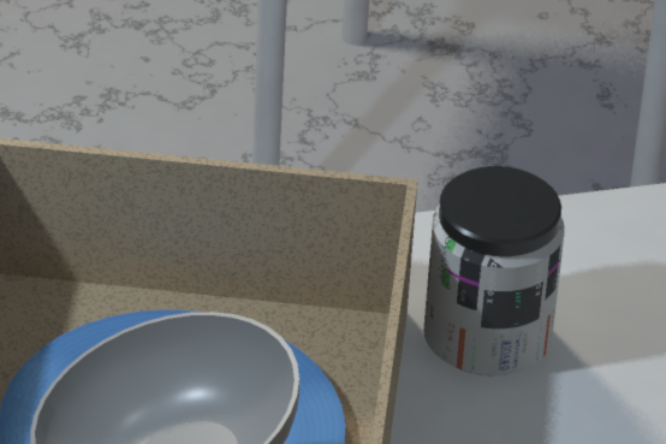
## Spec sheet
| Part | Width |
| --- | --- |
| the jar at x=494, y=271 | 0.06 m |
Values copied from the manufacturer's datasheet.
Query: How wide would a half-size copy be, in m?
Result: 0.03 m.
